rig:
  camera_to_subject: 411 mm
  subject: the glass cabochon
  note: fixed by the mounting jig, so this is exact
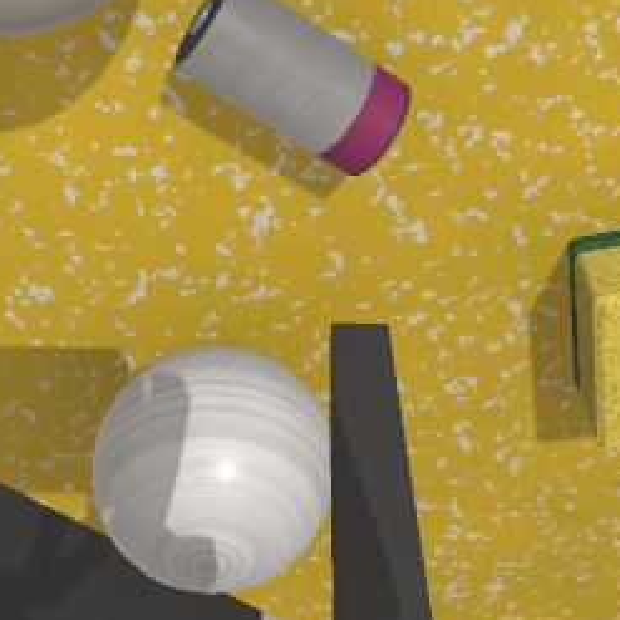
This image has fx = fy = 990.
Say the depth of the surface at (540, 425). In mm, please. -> approx. 321 mm
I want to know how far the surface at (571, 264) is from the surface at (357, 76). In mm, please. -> approx. 93 mm
